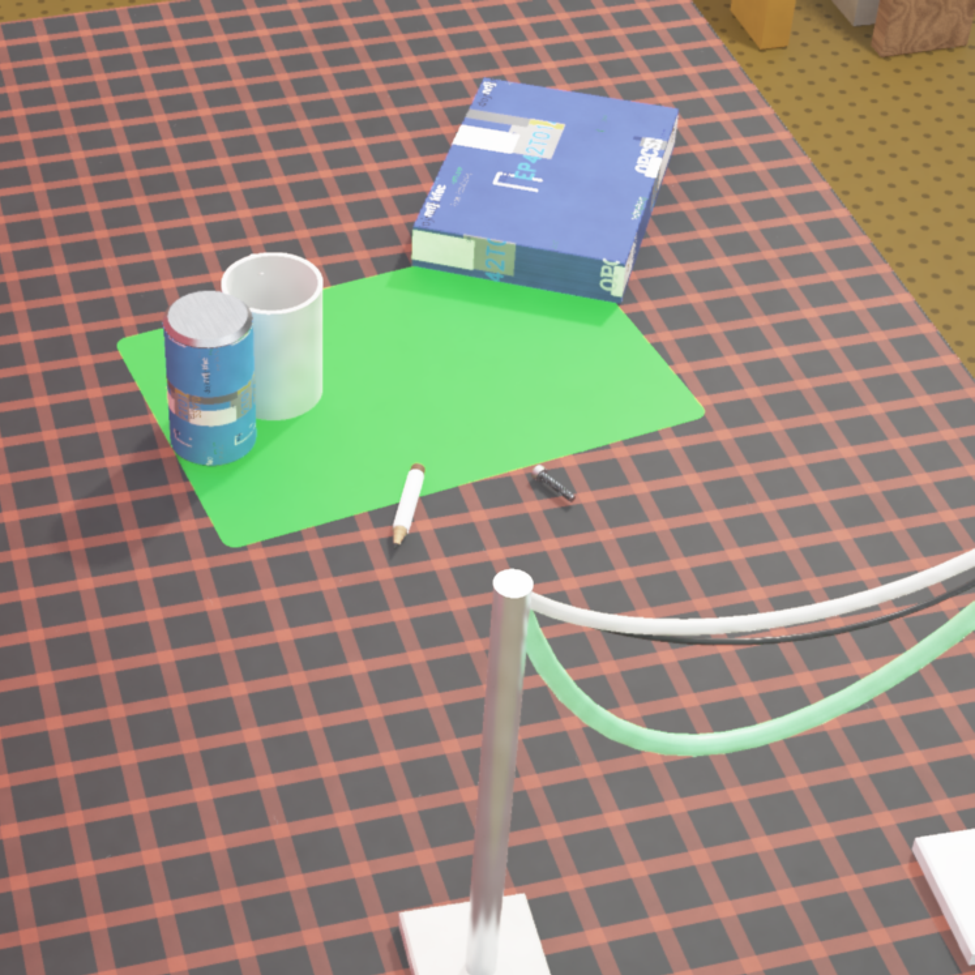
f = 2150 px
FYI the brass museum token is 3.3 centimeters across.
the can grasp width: 6 centimeters.
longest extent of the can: 13 centimeters.
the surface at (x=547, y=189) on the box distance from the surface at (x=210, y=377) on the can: 42 centimeters.
